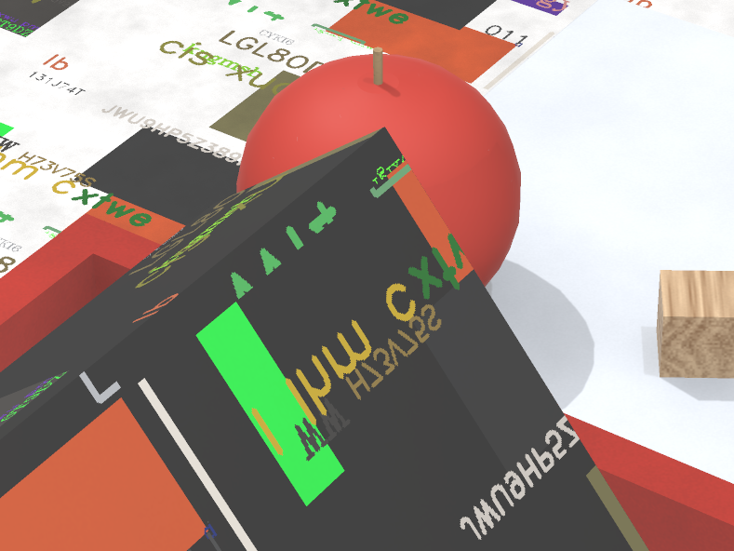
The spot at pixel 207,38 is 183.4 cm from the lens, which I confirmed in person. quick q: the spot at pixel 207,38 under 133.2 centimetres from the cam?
No.
